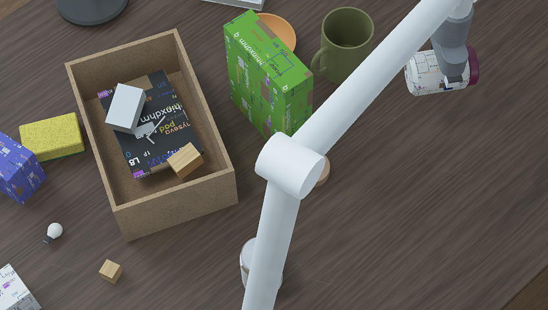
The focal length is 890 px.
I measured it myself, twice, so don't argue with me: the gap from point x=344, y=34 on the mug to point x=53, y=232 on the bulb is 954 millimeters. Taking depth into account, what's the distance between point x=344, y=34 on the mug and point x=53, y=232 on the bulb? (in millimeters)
954
